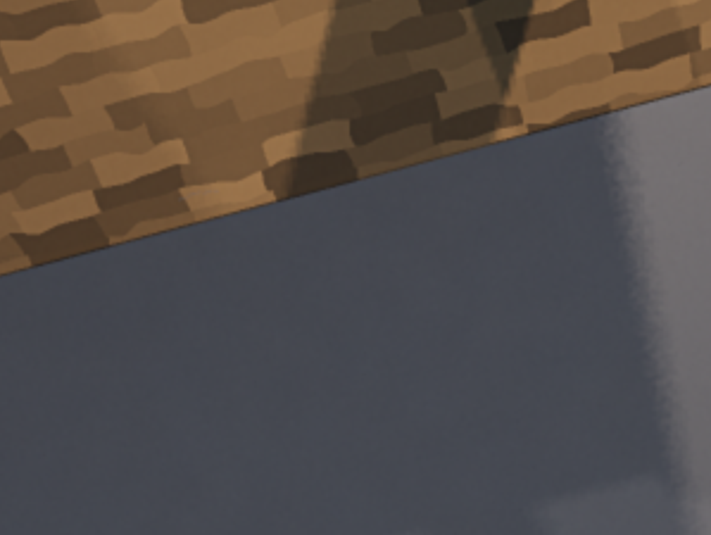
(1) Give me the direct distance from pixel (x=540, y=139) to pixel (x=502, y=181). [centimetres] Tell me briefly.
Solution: Close to 7.2 cm.
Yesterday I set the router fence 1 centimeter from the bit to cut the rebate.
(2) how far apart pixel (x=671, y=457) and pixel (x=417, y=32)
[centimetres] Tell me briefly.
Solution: Close to 138.6 cm.
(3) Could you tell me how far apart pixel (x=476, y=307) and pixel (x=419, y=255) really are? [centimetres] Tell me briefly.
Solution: roughly 11.1 cm
